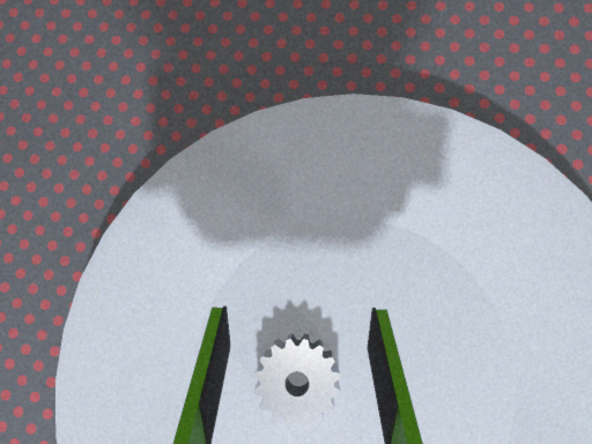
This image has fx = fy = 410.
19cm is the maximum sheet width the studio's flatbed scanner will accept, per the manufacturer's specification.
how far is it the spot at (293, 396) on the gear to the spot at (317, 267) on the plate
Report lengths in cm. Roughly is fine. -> I'd say 5cm.
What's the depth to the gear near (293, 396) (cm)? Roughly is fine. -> Roughly 15cm from the viewpoint.
